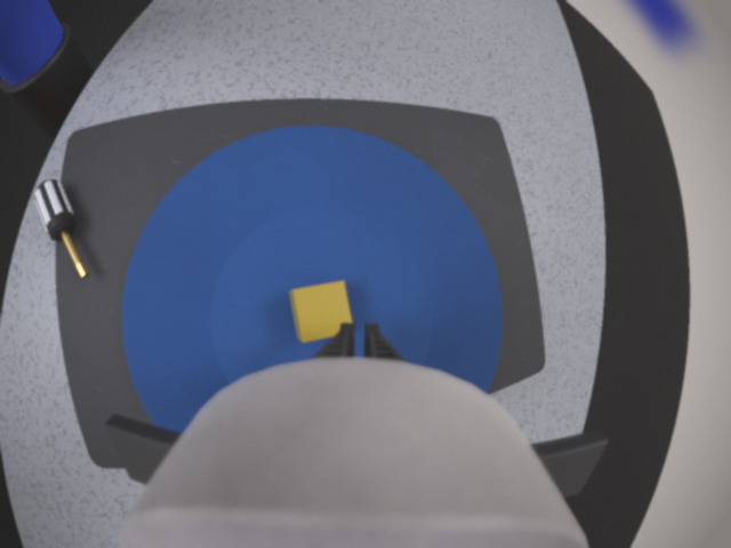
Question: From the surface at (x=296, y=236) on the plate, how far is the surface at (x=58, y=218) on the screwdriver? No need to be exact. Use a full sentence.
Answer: In the real scene, the surface at (x=296, y=236) on the plate and the surface at (x=58, y=218) on the screwdriver are separated by 0.17 metres, point to point.

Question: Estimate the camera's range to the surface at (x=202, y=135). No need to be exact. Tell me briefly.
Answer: The depth of the surface at (x=202, y=135) is 0.19 metres.

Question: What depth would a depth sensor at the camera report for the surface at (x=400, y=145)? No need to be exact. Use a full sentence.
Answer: In camera coordinates, the surface at (x=400, y=145) has a depth of 0.24 metres.

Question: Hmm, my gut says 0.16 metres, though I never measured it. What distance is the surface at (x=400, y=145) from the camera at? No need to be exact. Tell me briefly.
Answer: The surface at (x=400, y=145) sits 0.24 metres from the camera.

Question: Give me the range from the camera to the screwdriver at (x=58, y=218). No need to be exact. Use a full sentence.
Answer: The screwdriver at (x=58, y=218) has a depth from the camera of 0.14 metres.

